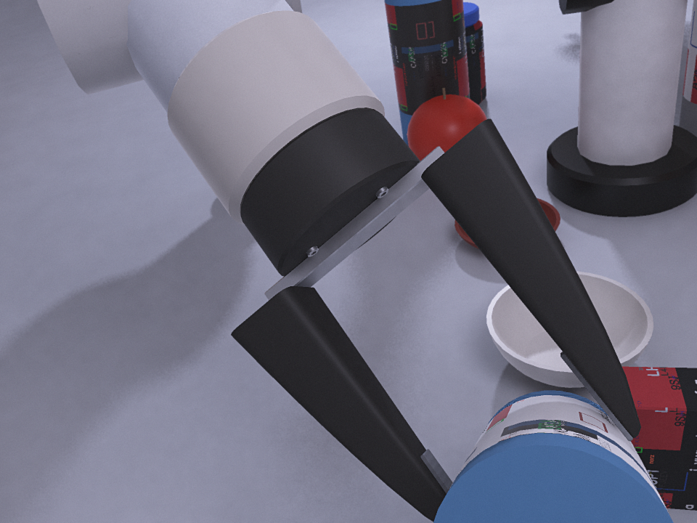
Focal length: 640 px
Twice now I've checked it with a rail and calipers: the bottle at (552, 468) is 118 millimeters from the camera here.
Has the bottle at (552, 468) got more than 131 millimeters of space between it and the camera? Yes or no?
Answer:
No.
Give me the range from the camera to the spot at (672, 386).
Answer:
221 millimeters.
